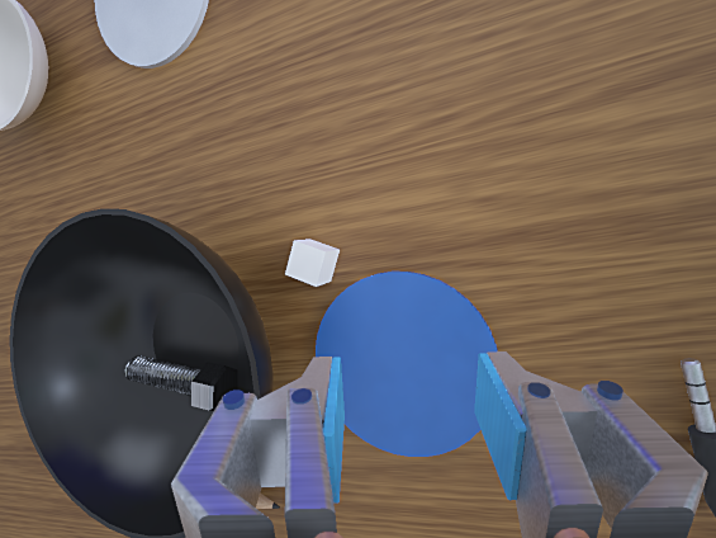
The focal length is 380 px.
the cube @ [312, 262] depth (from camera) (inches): 7.8
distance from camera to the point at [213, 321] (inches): 9.5
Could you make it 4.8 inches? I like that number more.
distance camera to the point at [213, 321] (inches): 9.5
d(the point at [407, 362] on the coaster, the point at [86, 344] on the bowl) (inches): 8.3
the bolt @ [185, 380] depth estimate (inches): 9
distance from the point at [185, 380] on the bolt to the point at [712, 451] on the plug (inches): 10
